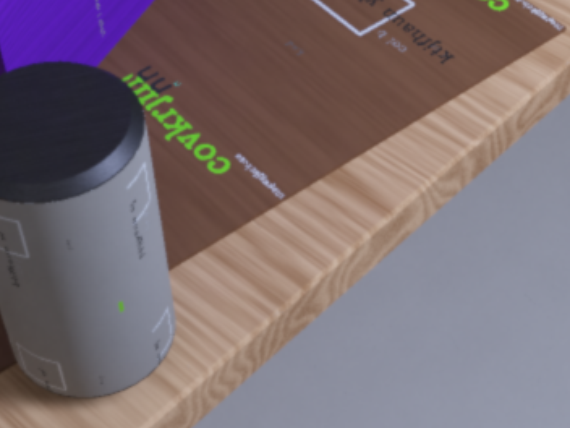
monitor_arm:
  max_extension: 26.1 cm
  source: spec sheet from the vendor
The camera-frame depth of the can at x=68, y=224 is 40.7 cm.
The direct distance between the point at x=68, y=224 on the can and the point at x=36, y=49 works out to 17.4 cm.
